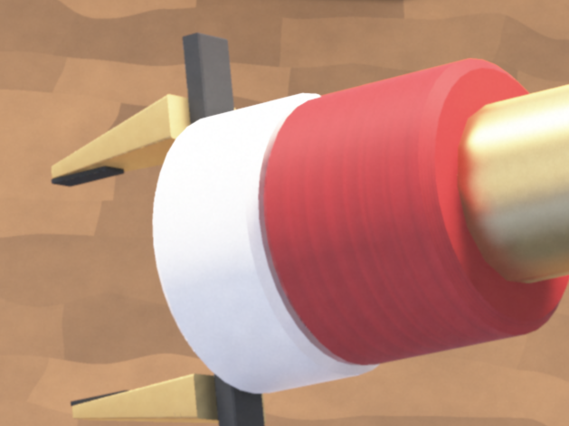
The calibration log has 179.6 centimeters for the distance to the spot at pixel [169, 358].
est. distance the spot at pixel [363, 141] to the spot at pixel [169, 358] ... 112.8 centimeters
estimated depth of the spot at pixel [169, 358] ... 179.6 centimeters
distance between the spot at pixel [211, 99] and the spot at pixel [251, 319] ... 5.5 centimeters
